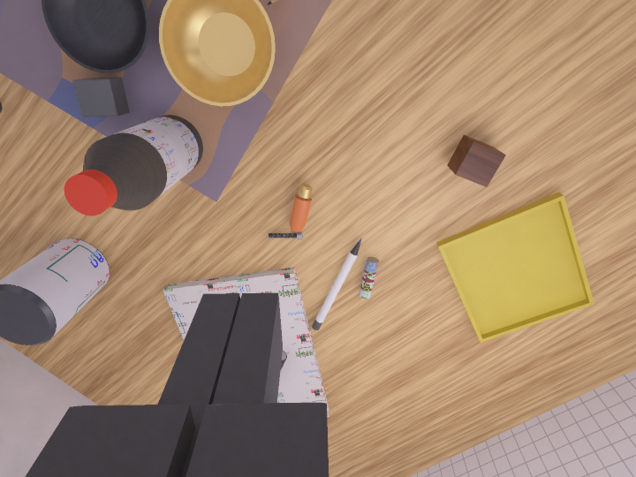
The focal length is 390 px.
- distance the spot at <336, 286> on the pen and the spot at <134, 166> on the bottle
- Approximately 0.261 meters.
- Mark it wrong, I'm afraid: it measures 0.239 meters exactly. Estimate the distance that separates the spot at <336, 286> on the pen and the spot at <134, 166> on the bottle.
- 0.239 meters.
